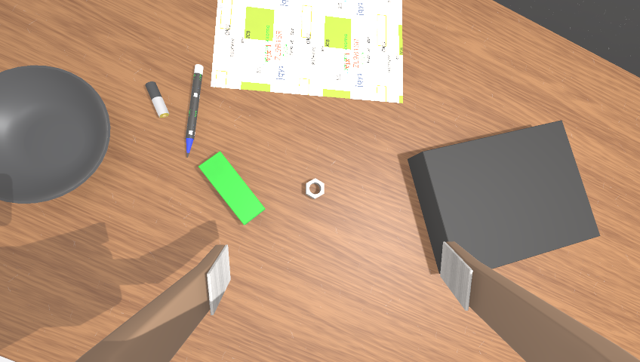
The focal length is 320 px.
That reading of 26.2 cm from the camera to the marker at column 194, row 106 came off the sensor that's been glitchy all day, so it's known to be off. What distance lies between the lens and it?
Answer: Depth: 45.5 cm.
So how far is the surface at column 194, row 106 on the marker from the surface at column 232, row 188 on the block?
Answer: Looks like 13 cm.
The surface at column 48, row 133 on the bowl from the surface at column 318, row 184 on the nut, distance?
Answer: That's roughly 37 cm.
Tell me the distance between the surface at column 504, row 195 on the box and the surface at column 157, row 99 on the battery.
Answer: Straight line: 50.7 cm.
